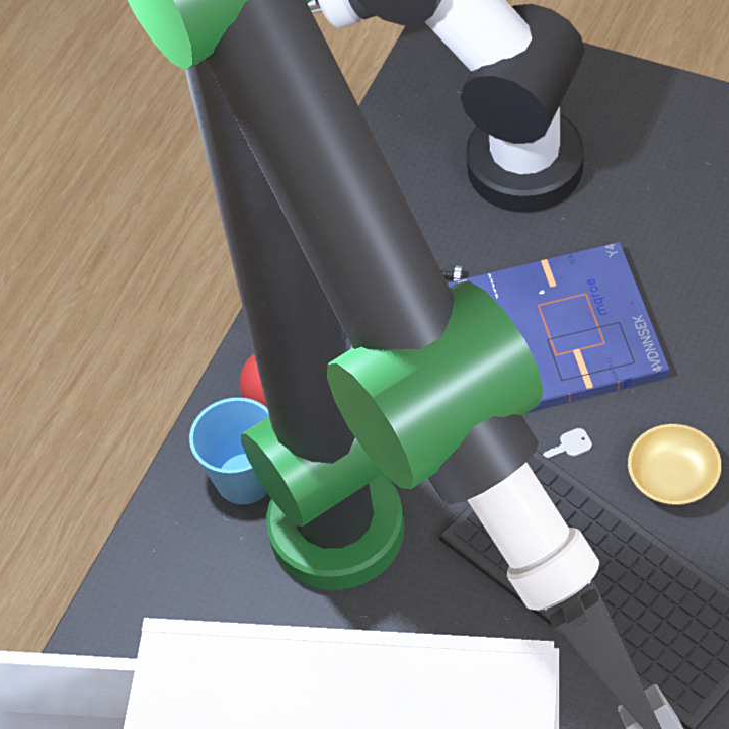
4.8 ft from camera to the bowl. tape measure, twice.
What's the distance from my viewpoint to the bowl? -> 4.8 ft
